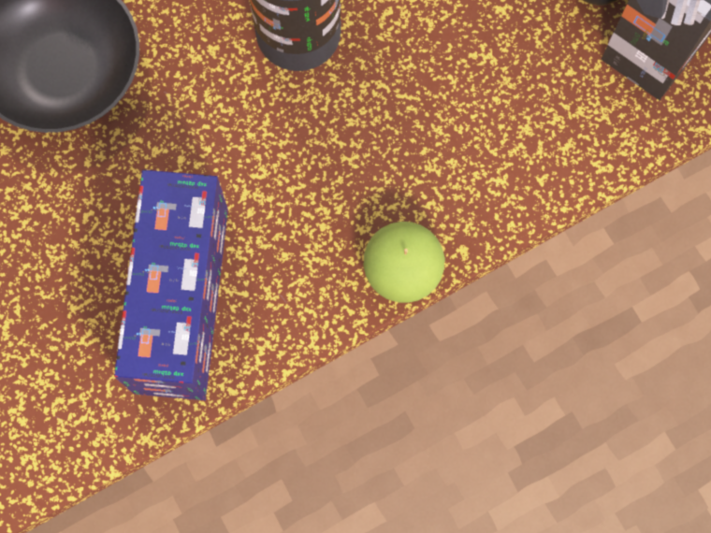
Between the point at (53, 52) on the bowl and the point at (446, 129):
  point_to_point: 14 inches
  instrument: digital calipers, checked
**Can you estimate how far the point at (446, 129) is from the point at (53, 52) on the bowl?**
14 inches

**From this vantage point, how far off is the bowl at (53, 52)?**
47.4 inches

